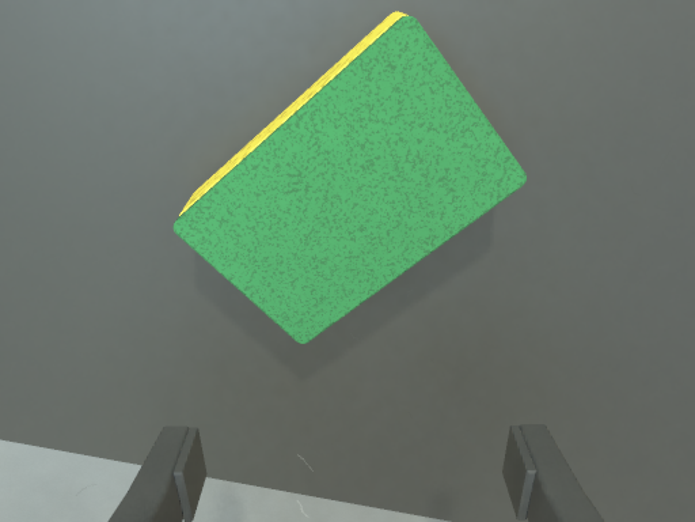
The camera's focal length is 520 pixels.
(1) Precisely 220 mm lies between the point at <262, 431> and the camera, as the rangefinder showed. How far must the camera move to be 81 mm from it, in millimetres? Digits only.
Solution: 139
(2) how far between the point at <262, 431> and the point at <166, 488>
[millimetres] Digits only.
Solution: 112
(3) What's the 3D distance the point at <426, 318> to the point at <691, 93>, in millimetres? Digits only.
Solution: 111
